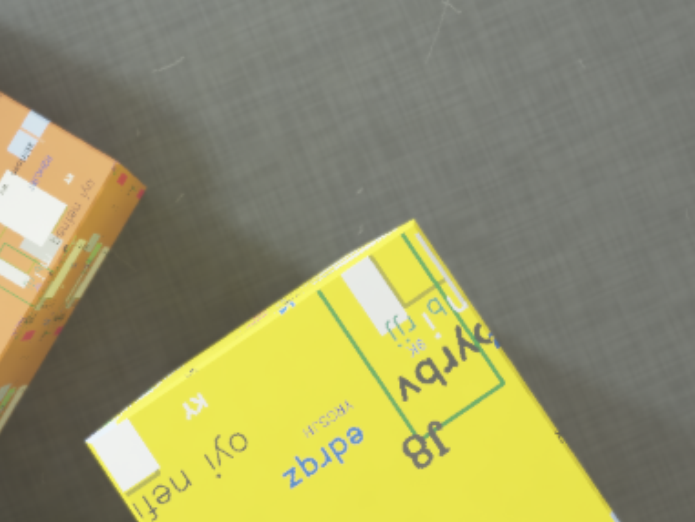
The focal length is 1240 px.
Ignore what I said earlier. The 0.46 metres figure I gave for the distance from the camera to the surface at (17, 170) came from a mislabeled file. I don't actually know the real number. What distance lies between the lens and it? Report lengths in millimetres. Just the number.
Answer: 322
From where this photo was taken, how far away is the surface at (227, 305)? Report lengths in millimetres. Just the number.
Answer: 400
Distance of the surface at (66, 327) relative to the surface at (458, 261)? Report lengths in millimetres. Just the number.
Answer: 129
